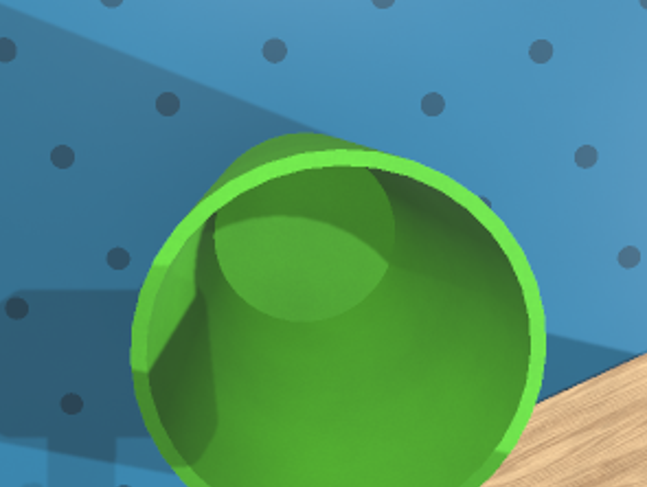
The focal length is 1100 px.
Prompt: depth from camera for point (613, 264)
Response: ~31.8cm

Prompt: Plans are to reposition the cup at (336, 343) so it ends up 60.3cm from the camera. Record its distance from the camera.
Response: ~29.6cm

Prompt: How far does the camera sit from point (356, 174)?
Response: ~30.1cm

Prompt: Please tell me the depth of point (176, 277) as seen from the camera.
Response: ~23.6cm

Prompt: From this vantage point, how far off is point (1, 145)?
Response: ~29.5cm

